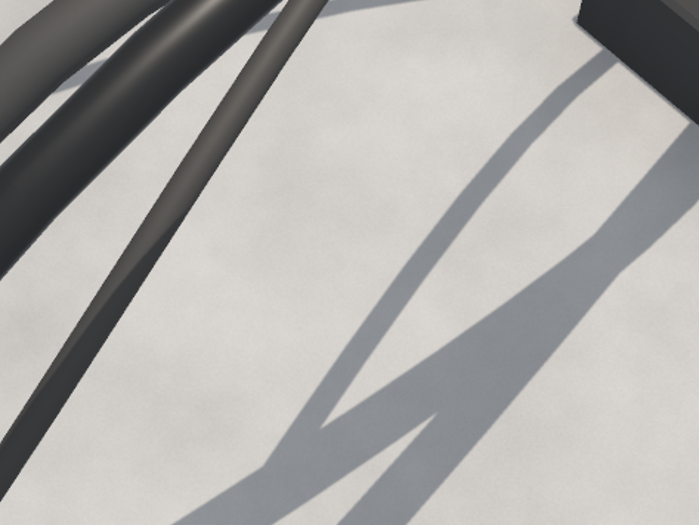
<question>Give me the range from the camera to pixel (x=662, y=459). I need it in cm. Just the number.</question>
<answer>54.1</answer>
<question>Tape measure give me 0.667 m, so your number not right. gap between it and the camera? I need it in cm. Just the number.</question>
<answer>66.7</answer>
